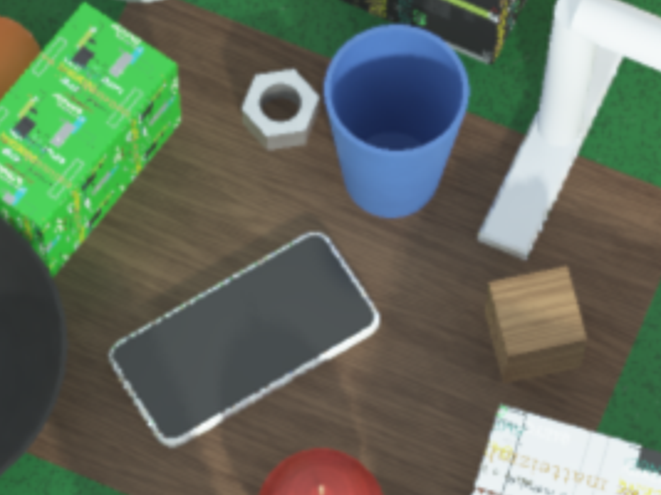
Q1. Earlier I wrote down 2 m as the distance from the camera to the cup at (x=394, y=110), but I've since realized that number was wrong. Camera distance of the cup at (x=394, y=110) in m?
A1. 1.9 m.

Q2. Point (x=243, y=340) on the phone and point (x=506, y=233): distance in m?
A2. 0.16 m.

